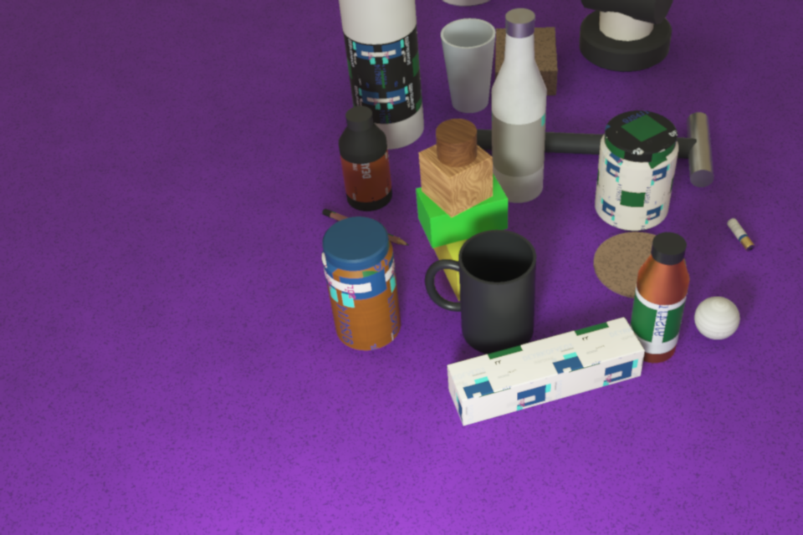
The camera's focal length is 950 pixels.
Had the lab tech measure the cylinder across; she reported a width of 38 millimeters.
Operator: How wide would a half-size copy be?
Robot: 19 millimeters
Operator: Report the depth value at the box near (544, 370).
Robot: 889 millimeters
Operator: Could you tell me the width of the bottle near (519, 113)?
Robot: 57 millimeters
